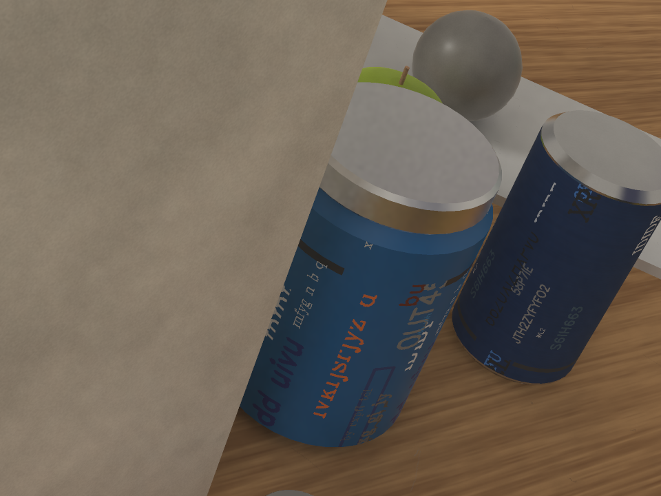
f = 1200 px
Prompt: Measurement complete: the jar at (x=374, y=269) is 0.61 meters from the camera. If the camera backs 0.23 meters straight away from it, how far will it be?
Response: 0.84 meters

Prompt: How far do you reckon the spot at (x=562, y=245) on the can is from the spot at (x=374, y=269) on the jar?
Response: 0.166 meters

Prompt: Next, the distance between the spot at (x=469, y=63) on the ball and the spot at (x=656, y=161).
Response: 0.259 meters

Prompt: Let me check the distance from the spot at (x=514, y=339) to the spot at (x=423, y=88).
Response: 0.204 meters

